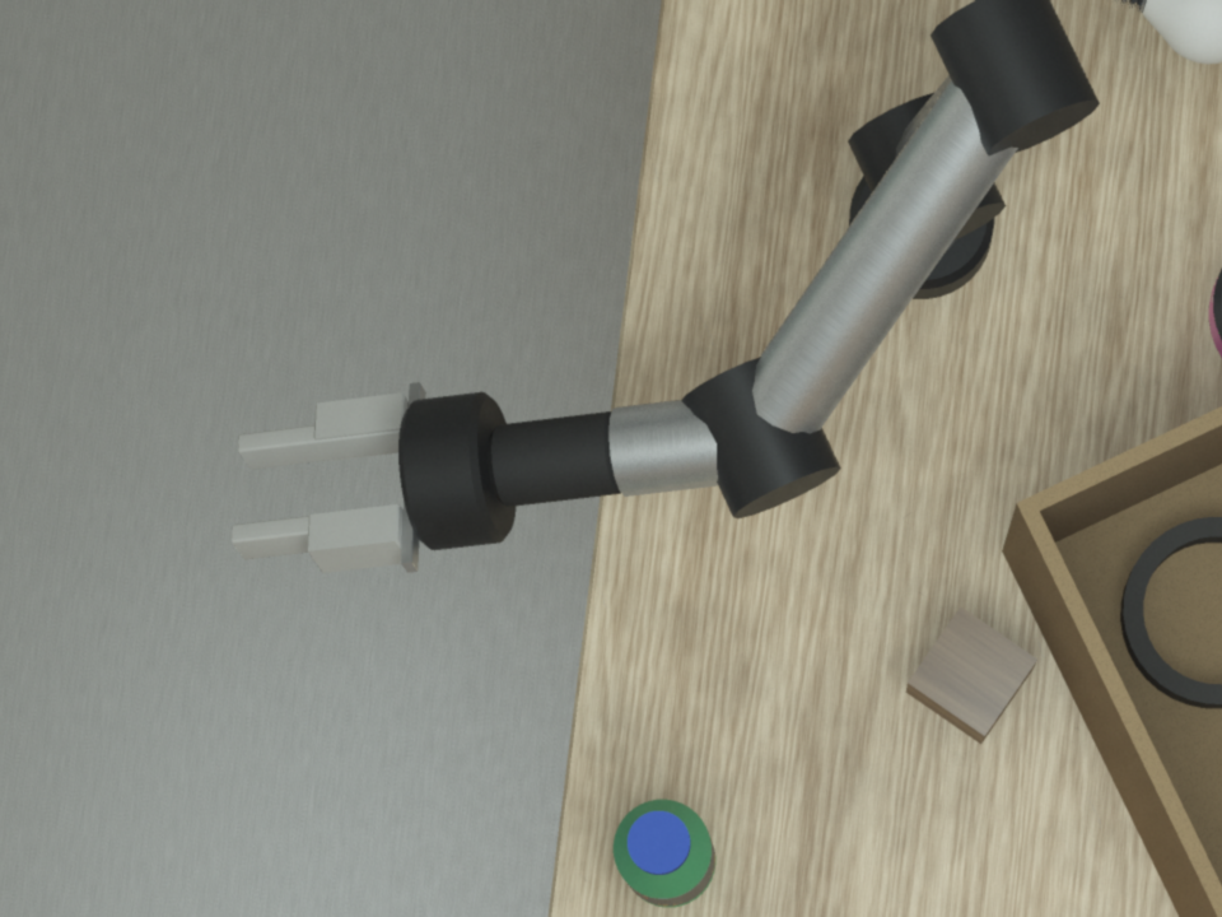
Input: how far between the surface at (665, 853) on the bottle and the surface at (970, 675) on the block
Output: 20 cm
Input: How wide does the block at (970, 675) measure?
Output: 5 cm
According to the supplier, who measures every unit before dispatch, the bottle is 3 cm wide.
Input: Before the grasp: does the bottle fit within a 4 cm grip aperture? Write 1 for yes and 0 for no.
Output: 1
